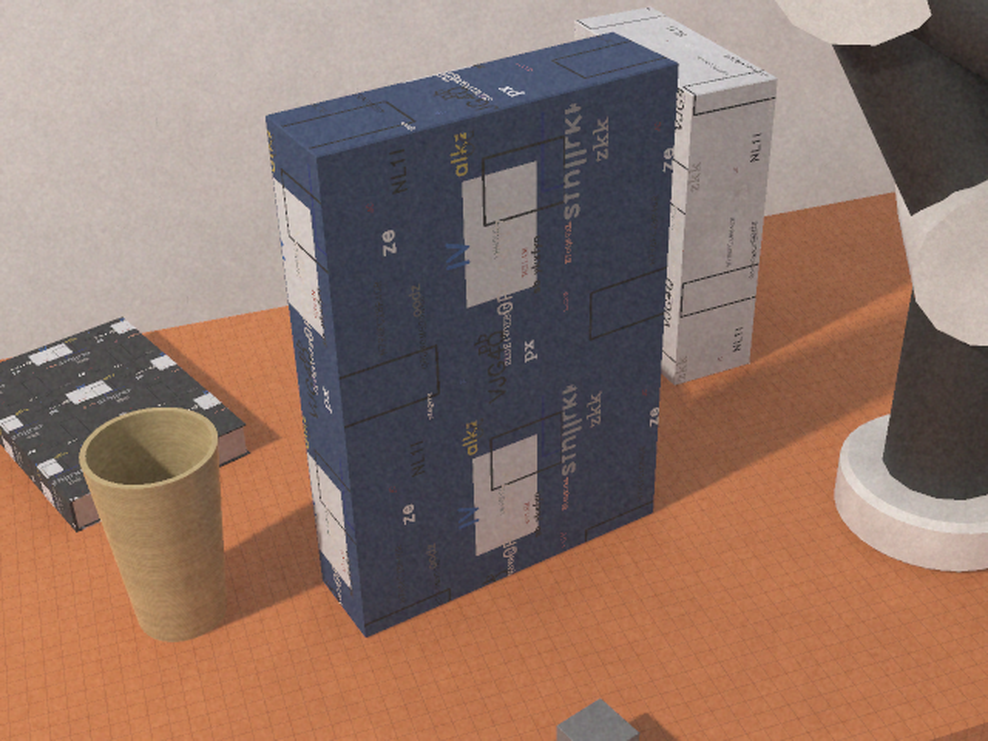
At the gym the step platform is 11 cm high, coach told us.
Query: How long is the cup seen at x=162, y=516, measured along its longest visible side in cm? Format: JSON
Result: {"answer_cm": 12.4}
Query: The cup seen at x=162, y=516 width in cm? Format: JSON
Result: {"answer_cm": 5.9}
